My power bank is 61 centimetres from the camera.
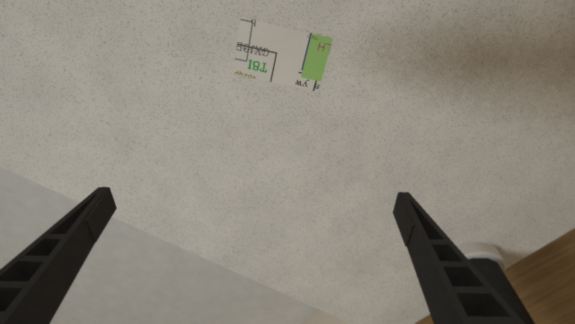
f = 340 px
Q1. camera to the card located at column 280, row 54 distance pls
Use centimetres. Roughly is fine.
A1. 33

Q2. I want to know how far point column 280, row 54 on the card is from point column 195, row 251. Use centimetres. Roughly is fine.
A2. 30

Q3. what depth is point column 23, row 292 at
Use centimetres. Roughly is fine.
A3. 9

